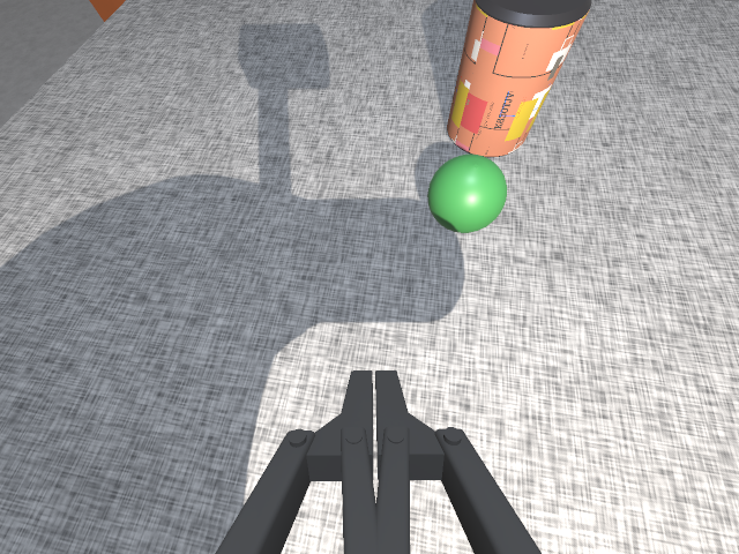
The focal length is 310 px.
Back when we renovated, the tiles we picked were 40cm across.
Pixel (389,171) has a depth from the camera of 28.3cm.
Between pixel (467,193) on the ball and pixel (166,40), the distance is 44.9cm.
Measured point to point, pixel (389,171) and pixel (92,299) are 26.2cm apart.
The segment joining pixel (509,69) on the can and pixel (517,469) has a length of 25.7cm.
